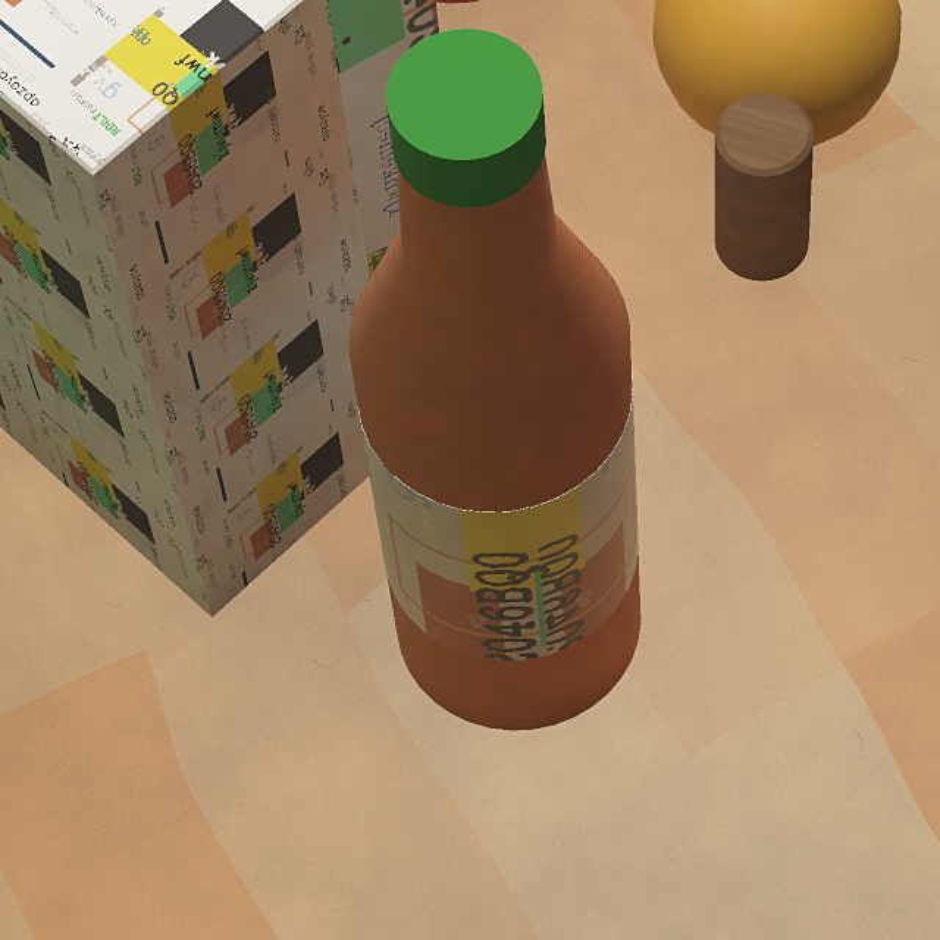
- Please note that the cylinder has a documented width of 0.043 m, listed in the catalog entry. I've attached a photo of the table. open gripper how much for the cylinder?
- 0.043 m
